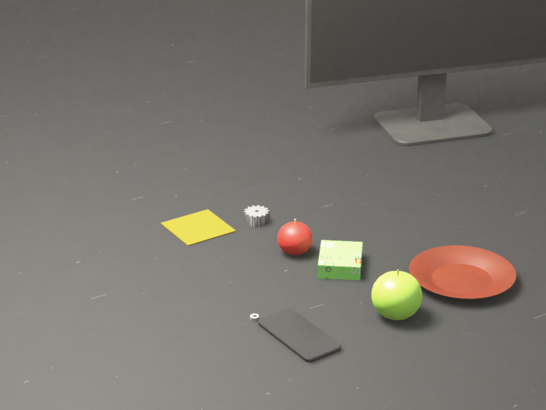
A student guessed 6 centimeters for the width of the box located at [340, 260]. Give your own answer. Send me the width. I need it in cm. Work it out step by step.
Depth ≈ 225.2 cm
Endpoints: (318, 259), (360, 261)
Size in the image = √((360 − 318)² + (261 − 259)²) = 42 px
Focal length ≈ 1310 px
True size = depth × size in the image ÷ focal length = 225.2 × 42 ÷ 1310 = 7.2 cm
